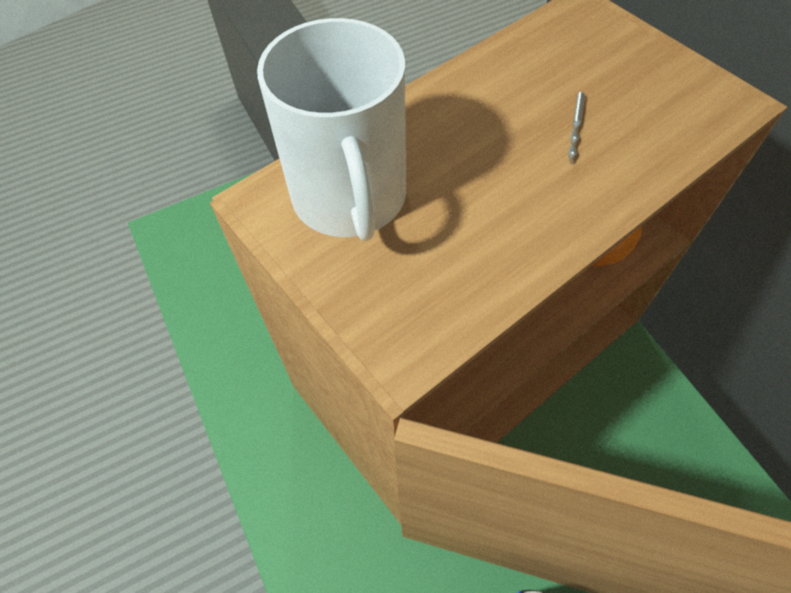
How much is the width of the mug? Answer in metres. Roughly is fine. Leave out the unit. 0.08
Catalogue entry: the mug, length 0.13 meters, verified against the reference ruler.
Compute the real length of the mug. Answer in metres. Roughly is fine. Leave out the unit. 0.13
